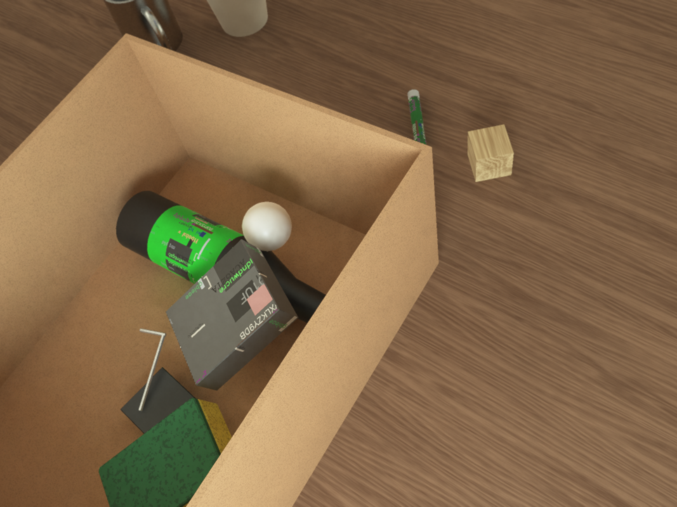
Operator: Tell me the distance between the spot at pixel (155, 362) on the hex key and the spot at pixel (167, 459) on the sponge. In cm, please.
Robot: 9.9cm
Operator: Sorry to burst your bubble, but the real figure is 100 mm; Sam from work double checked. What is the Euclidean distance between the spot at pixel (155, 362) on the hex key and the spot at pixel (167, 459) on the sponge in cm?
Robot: 10cm
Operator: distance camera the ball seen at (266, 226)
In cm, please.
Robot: 59.7cm
